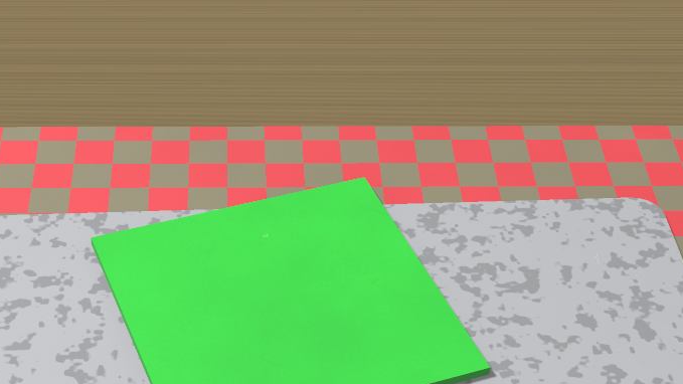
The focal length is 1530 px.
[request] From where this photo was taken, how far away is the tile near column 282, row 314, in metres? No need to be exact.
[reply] 0.43
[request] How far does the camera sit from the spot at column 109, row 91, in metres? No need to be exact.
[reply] 0.93
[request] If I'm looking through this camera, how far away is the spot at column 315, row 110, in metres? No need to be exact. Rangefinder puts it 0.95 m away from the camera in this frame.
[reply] 0.95
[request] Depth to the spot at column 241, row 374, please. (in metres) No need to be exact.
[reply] 0.41
